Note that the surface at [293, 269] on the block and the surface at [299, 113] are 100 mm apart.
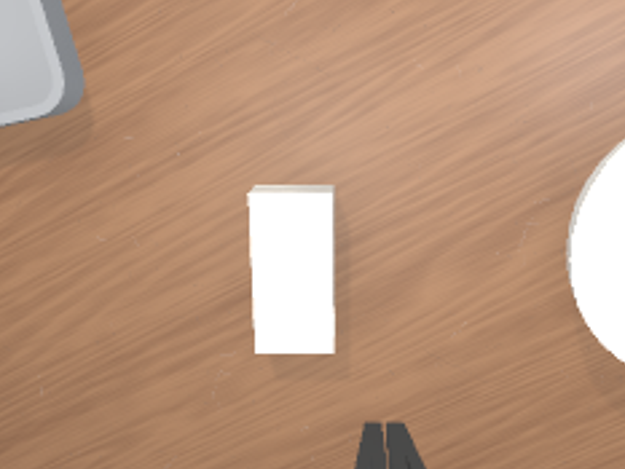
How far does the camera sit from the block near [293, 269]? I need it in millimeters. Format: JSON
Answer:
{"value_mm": 352}
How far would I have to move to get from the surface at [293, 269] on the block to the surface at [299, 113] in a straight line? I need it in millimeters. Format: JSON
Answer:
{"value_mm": 100}
